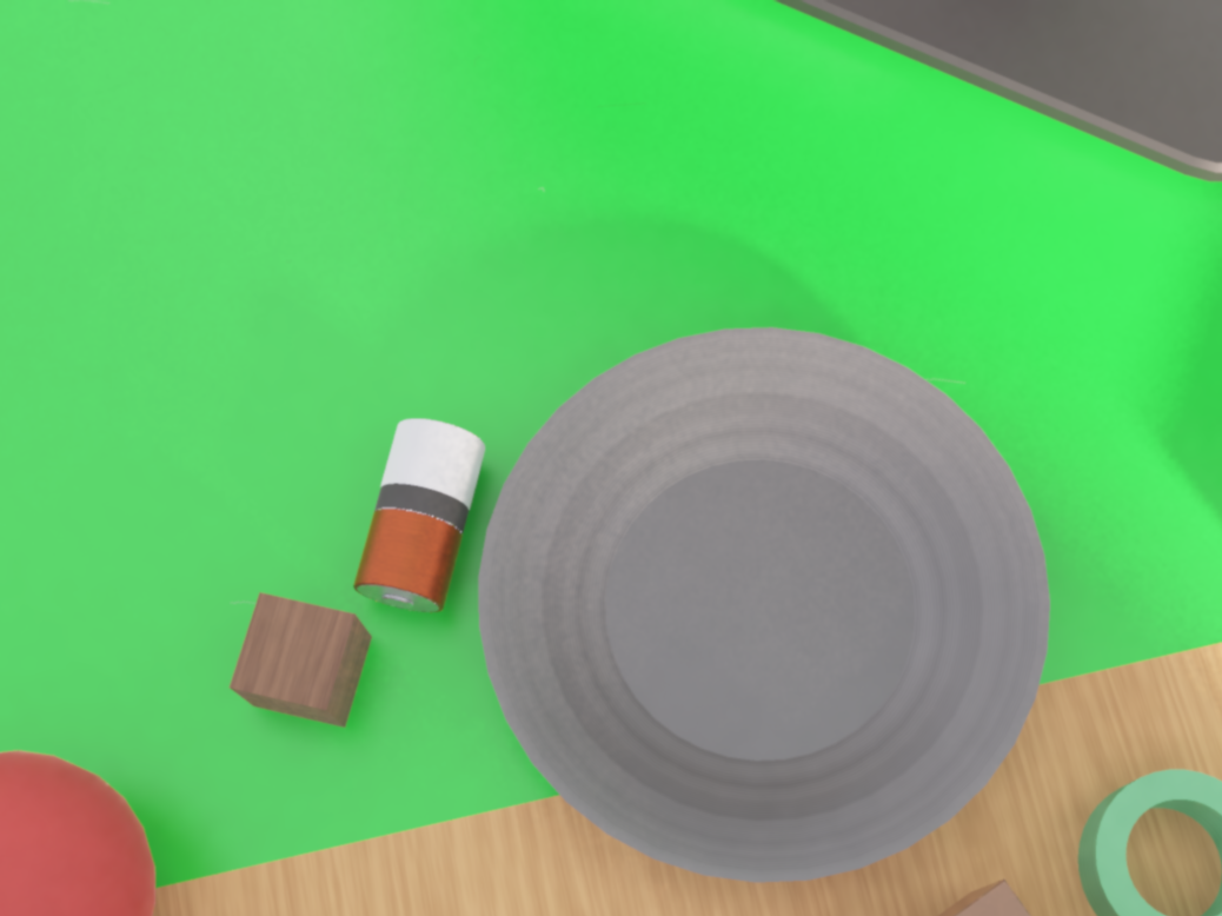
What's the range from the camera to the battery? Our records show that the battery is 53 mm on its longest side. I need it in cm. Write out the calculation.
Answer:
Real span ≈ 5.3 cm (given)
Edges: (395, 607), (445, 424)
Span in pixels = √((445 - 395)² + (607 - 424)²) = 190 px
Focal length ≈ 1580 px
Depth = focal length × real span / span in pixels = 1580 × 5.3 / 190 = 44.1 cm
